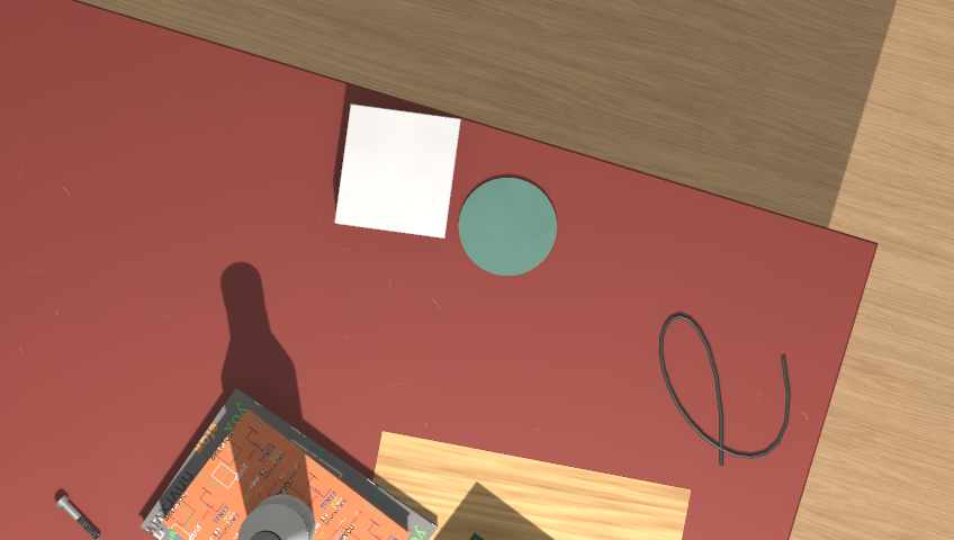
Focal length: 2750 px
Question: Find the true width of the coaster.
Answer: 0.09 m.

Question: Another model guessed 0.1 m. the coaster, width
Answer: 0.09 m.

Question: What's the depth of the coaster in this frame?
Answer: 2.56 m.

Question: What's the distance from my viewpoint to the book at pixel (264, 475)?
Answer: 2.51 m.

